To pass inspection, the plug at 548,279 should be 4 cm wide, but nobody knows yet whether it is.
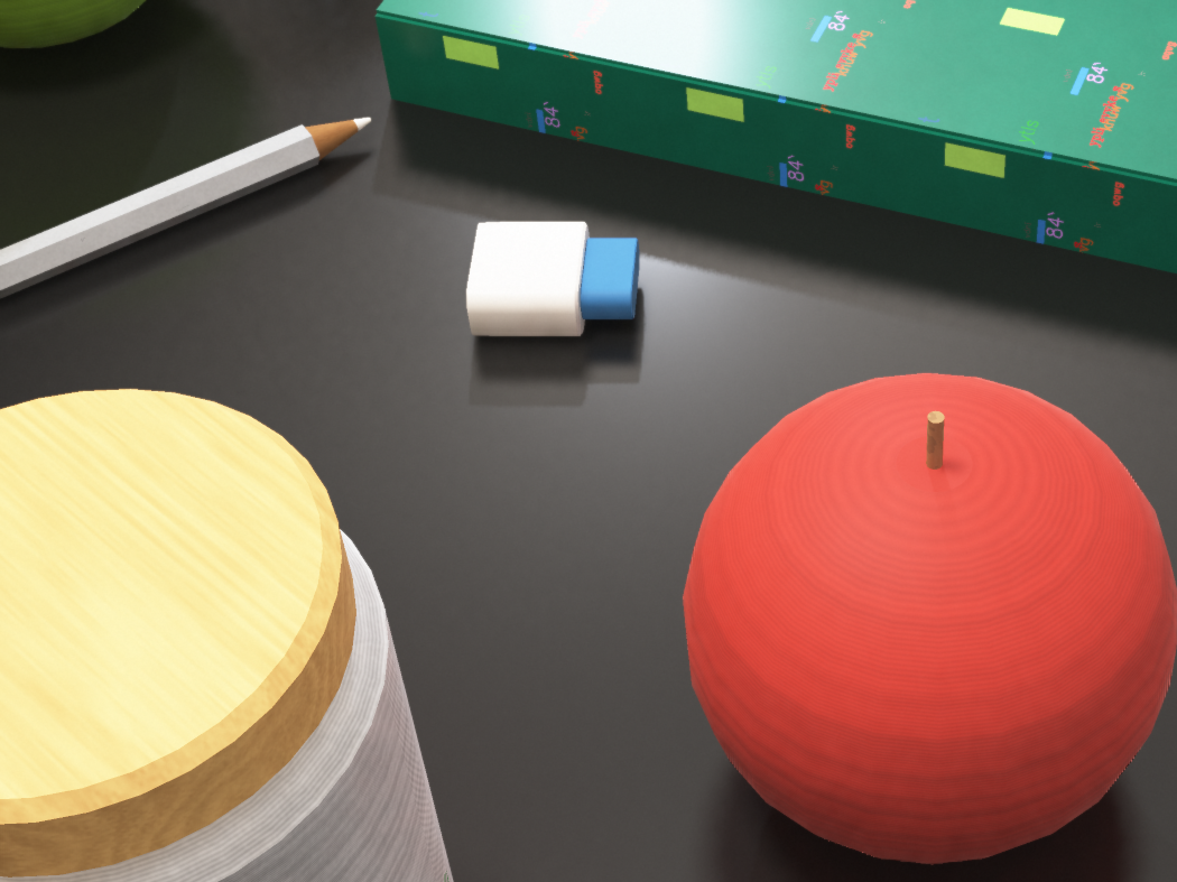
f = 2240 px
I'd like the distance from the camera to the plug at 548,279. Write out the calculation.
Actual size: about 3.4 cm
Edge pixels: (469, 279), (638, 279)
Size in the image = 638 - 469 = 169 px
Distance from the camera = focal length * actual size / size in the image = 2240 * 3.4 / 169 = 45.1 cm
